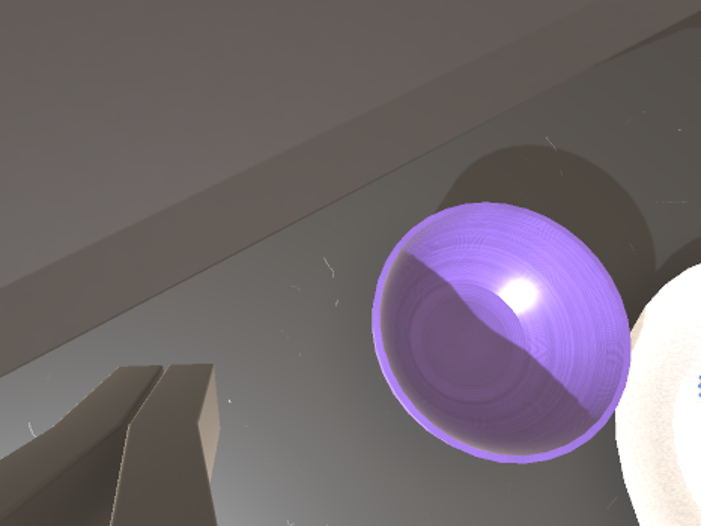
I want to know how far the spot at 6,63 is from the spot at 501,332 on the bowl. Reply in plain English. The direct distance between the spot at 501,332 on the bowl and the spot at 6,63 works out to 1.326 metres.
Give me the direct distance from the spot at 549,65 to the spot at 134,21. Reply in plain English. The segment joining the spot at 549,65 and the spot at 134,21 has a length of 1.068 metres.
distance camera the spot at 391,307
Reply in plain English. The distance from the camera to the spot at 391,307 is 0.244 metres.
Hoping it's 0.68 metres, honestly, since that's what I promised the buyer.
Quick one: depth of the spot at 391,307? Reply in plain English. The depth of the spot at 391,307 is 0.244 metres.
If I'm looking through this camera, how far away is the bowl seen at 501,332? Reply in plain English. The distance between the lens and the bowl seen at 501,332 is 0.263 metres.
